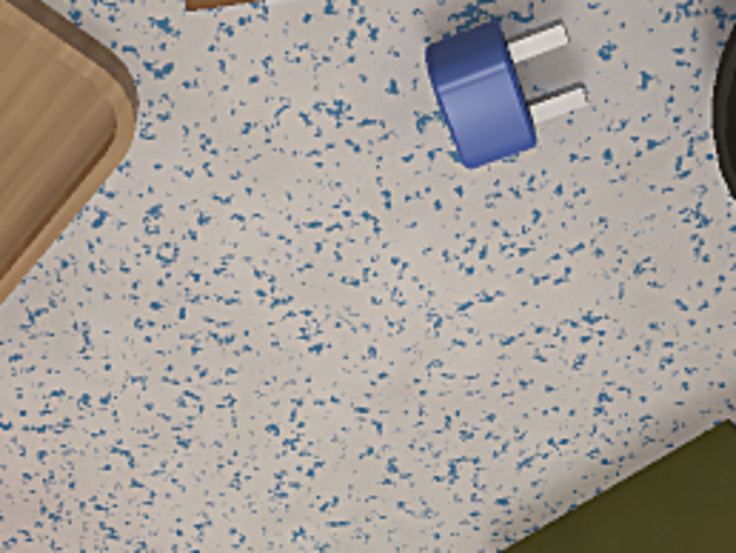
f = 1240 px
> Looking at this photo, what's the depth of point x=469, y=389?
roughly 0.474 metres
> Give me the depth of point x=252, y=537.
roughly 0.521 metres
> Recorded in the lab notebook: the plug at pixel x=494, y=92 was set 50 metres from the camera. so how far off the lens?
That 50 metres doesn't fit this picture. I'd estimate 0.373 metres.
